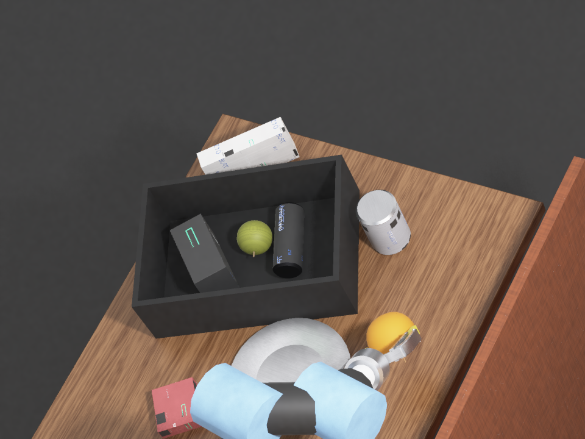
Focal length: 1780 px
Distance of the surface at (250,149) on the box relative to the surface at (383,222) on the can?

0.34 m

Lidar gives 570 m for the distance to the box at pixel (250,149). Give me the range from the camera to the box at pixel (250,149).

That 570 m doesn't fit this picture. I'd estimate 3.3 m.

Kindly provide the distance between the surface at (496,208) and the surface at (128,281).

Just about 0.7 m.

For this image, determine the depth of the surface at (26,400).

It's about 4.05 m away.

